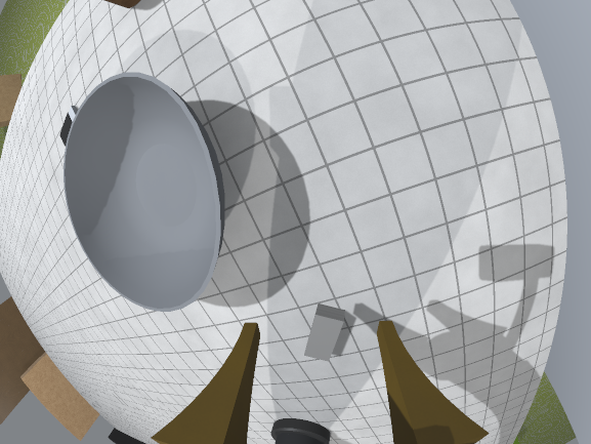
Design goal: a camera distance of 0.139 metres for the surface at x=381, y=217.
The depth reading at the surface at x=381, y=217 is 0.172 metres.
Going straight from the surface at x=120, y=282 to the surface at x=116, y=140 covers 0.126 metres.
